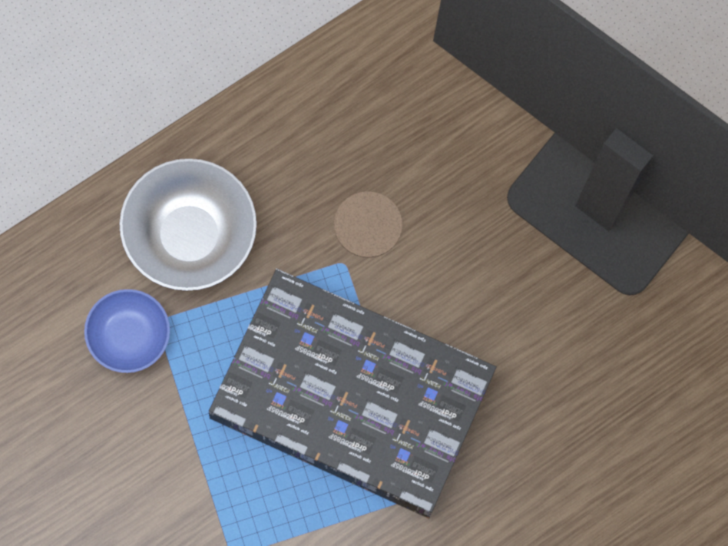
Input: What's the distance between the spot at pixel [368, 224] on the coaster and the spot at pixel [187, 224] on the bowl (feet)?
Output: Around 0.8 feet
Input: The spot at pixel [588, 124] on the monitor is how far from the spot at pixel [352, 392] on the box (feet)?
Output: Around 1.5 feet
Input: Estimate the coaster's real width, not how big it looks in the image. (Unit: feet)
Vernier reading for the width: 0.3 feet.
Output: 0.3 feet
